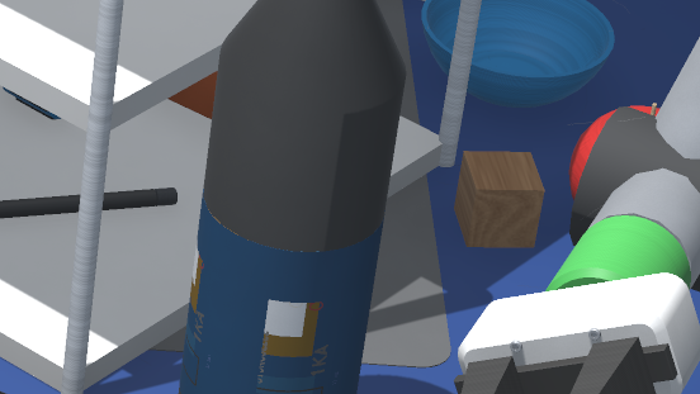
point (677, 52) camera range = 2.2 metres
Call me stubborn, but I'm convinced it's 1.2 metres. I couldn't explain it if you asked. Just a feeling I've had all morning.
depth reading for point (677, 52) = 2.2 metres
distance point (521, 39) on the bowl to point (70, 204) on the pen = 0.4 metres
